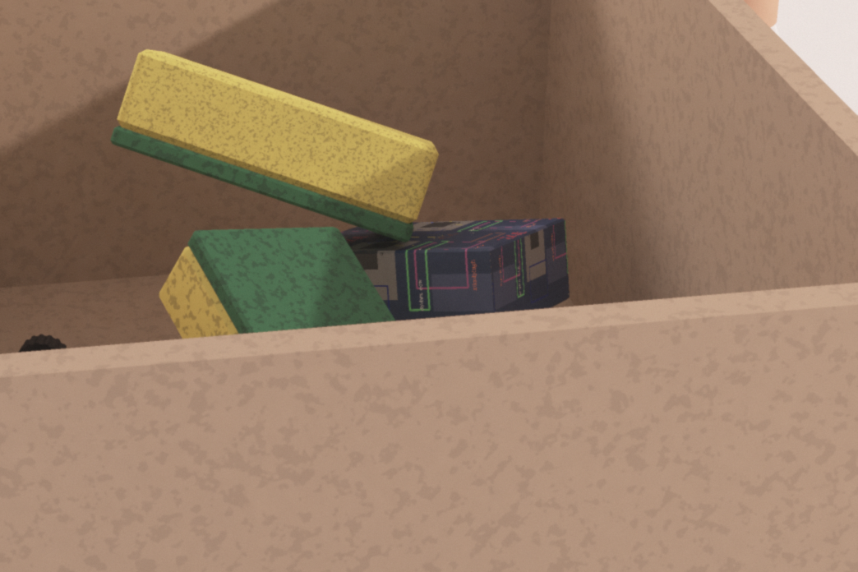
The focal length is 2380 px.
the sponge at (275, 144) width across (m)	0.03
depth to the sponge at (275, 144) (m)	0.75
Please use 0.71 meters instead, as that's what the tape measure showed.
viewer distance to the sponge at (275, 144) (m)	0.71
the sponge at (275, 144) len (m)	0.09
